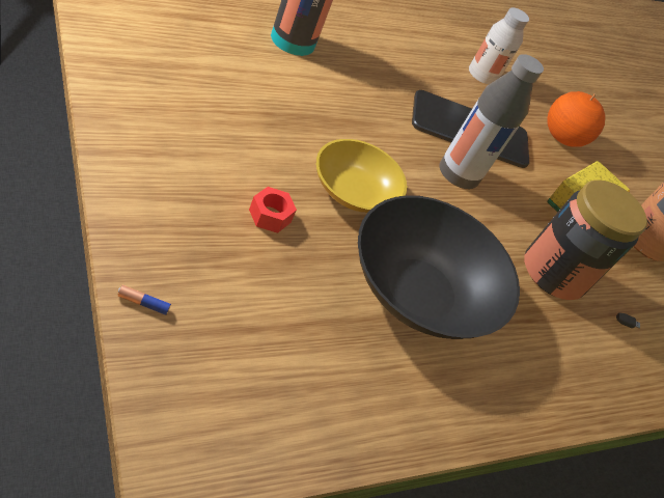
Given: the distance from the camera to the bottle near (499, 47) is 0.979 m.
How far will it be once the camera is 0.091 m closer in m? 0.888 m
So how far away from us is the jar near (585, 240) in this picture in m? about 0.728 m
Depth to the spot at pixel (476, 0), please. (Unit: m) about 1.171 m
